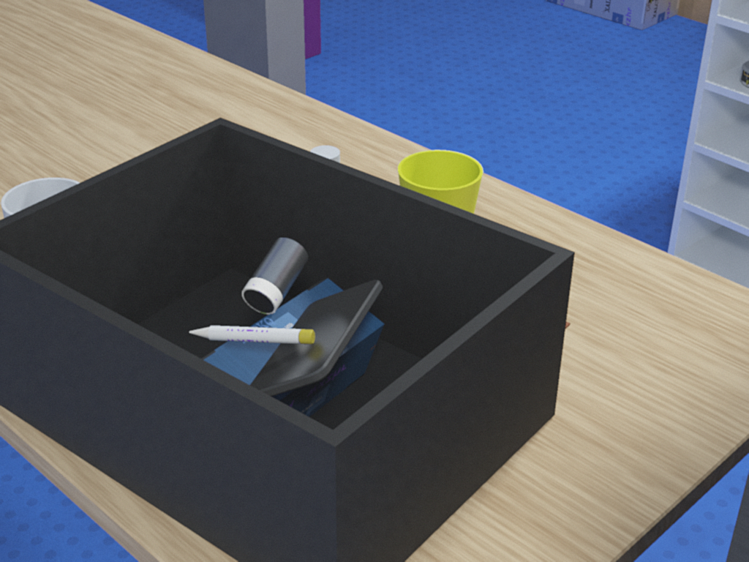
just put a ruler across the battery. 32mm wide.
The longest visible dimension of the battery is 69mm.
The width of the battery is 32mm.
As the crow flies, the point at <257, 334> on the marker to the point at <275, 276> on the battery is 87mm.
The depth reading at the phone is 869mm.
